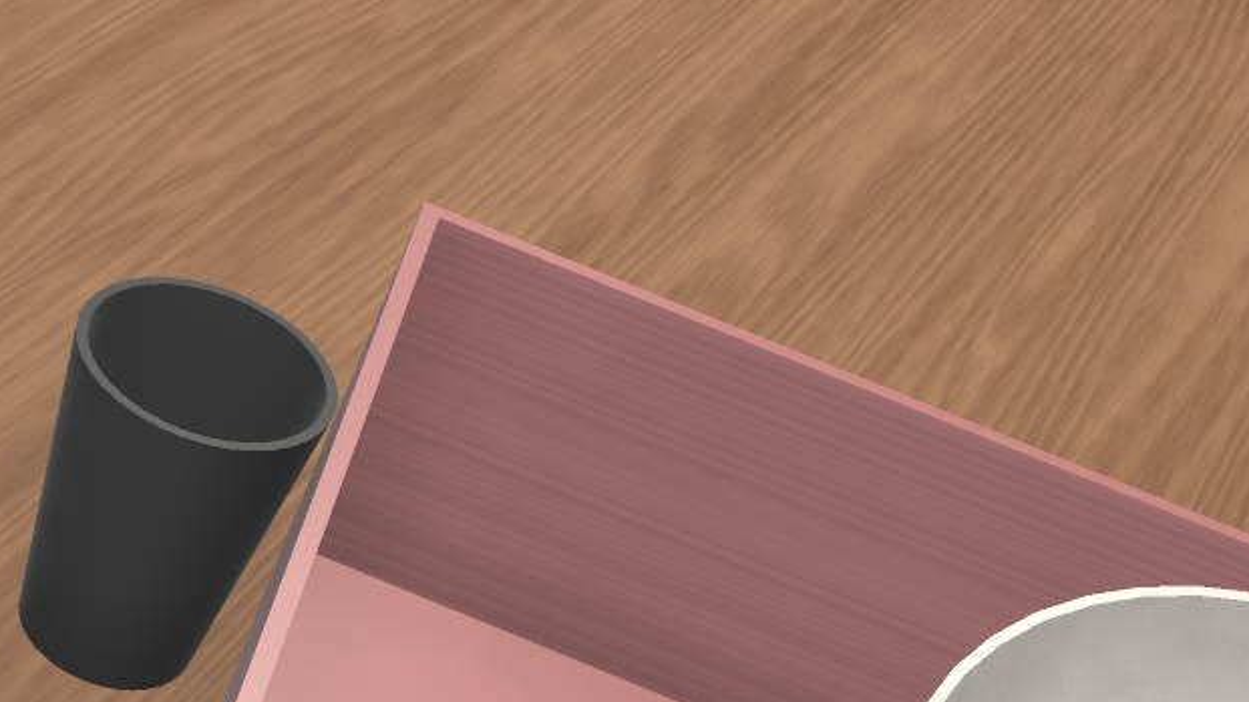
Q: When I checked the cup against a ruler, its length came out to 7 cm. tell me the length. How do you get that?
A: True size ~ 7.0 cm (from the question)
No estimate is needed, so the answer is 7.0 cm.
